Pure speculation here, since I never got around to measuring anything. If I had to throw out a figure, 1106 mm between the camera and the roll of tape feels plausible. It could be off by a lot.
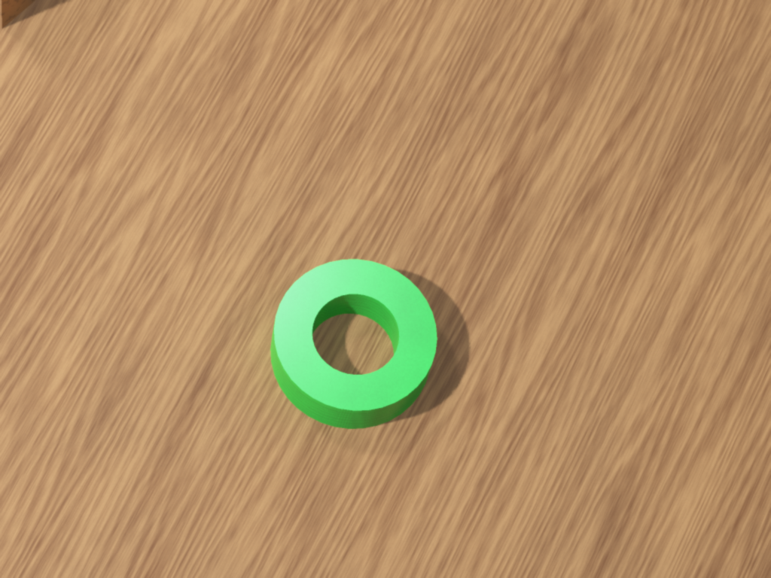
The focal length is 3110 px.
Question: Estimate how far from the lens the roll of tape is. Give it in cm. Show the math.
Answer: True size ≈ 5.9 cm
Endpoints: (275, 320), (430, 367)
Size in the image = √((430 - 275)² + (367 - 320)²) = 162 px
Distance = focal length · true size / size in the image = 3110 · 5.9 / 162 = 113.3 cm
